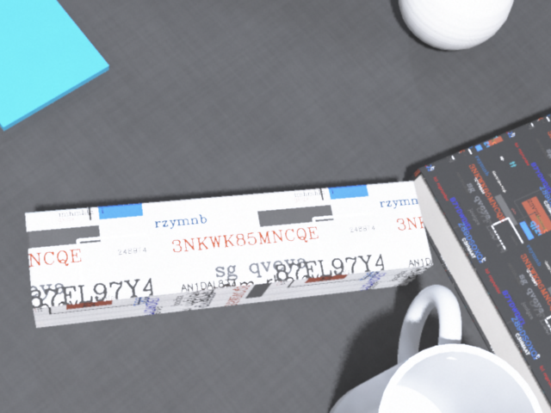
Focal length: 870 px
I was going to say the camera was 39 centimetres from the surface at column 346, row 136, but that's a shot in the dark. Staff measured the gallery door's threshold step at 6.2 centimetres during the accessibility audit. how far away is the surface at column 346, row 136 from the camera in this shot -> 50 centimetres
